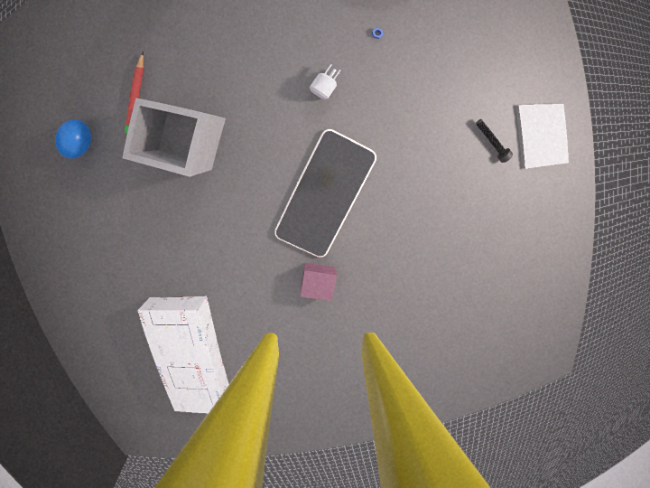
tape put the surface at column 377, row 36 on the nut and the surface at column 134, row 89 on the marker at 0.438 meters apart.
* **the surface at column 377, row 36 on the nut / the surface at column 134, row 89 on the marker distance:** 0.438 meters
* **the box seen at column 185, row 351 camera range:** 0.591 meters
